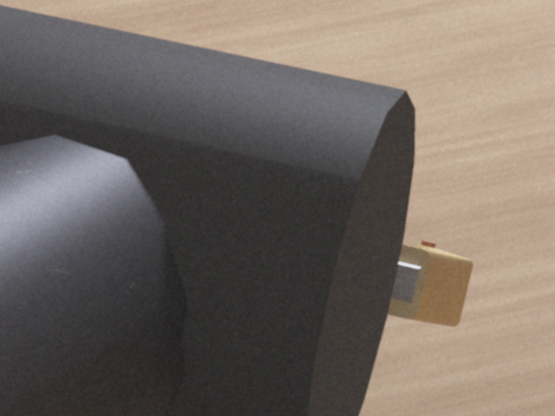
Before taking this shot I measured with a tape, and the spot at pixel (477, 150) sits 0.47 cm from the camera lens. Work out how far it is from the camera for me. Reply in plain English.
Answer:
That 0.47 cm doesn't fit this picture. I'd estimate 101.4 cm.
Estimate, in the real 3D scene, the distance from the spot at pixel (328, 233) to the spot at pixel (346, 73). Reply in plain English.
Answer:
69.2 cm or so.
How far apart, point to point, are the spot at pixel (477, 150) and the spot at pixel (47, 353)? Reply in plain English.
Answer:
~69 cm
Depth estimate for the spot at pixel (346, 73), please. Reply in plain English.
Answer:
That's 105.5 cm.
